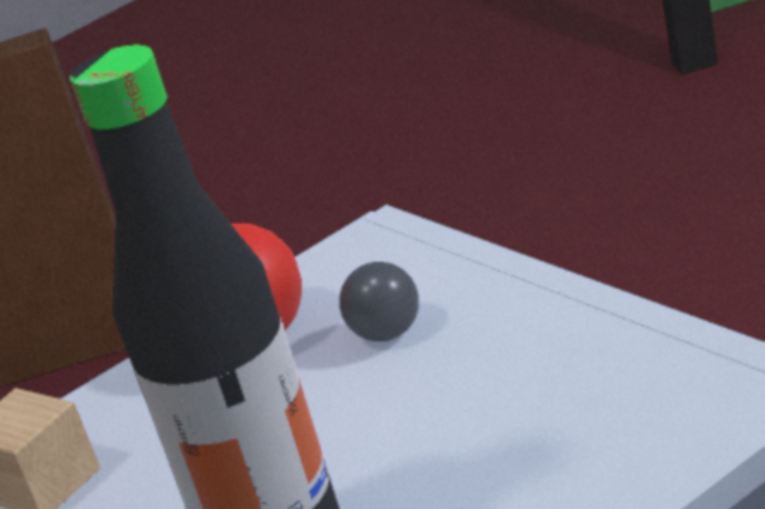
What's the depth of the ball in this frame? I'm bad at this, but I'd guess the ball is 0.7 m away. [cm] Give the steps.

Real span ~ 3.9 cm
Edges: (338, 301), (419, 301)
Span in the image = 419 - 338 = 81 px
Focal length ~ 1590 px
Depth = focal length * real span / span in the image = 1590 * 3.9 / 81 = 76.6 cm
